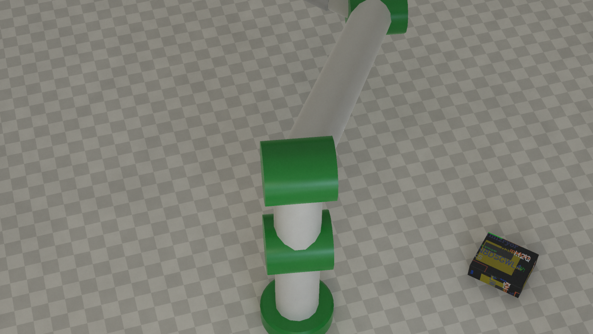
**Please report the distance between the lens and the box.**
Around 1.66 m.

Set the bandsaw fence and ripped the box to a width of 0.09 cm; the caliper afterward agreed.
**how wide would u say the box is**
It looks closer to 0.09 m, so I'd double-check that 0.09 cm.

